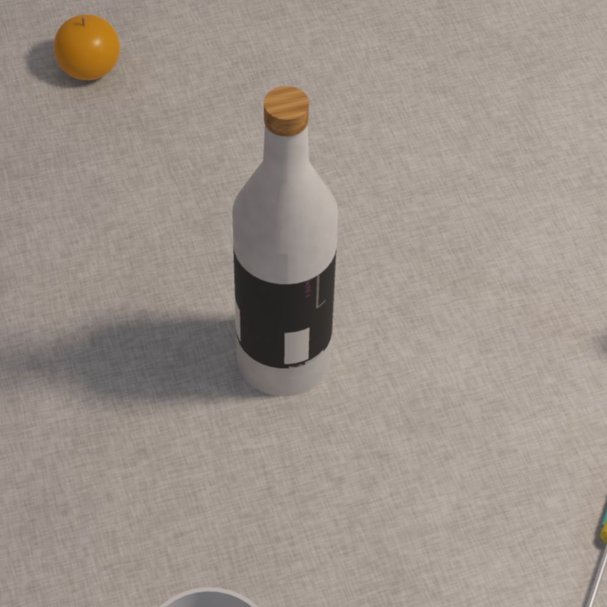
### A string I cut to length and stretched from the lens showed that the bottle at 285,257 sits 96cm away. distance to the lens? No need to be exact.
96cm

